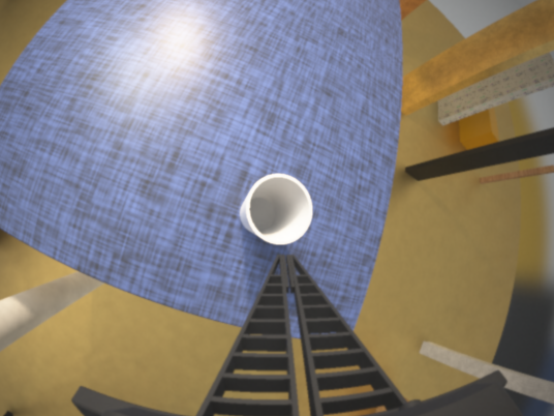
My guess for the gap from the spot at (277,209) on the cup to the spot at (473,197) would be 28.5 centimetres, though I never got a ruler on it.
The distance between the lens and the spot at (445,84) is 121.1 centimetres.
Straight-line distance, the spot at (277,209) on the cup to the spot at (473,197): 262.7 centimetres.
